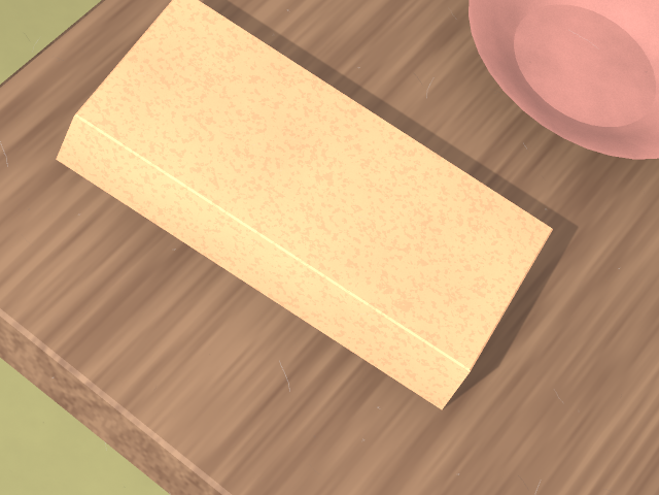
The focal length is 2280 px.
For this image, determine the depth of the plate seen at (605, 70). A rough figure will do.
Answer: ~124 centimetres
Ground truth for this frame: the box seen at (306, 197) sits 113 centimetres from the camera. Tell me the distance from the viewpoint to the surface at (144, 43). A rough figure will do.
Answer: ~115 centimetres
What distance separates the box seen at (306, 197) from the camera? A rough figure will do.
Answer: 113 centimetres
